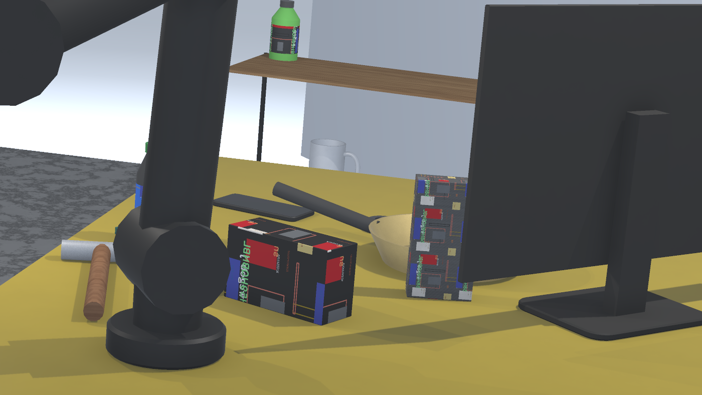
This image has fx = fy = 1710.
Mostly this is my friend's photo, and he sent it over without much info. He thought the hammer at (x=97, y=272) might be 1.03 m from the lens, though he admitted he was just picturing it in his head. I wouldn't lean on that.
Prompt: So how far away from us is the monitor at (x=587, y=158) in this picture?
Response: around 2.19 m

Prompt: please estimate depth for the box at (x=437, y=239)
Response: around 2.28 m

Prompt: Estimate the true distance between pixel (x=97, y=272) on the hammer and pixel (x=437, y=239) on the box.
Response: around 0.45 m

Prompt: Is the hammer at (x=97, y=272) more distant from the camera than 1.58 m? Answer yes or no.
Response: yes

